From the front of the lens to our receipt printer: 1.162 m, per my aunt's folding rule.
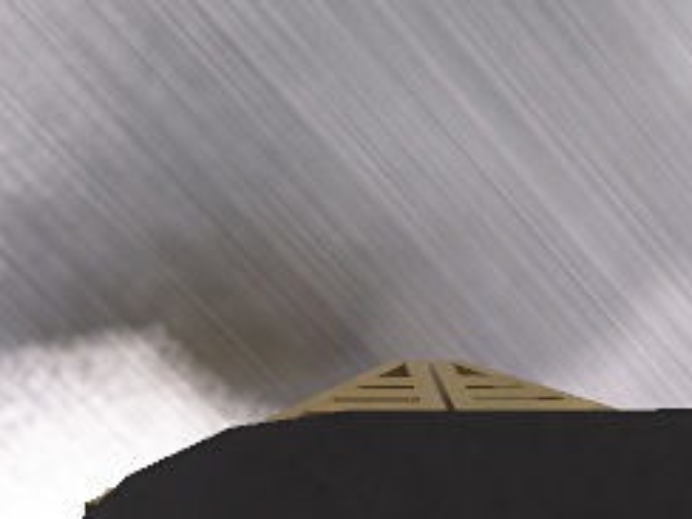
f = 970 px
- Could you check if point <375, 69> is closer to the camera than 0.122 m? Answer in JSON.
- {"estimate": false}
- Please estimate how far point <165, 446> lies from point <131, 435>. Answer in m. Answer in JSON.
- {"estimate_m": 0.006}
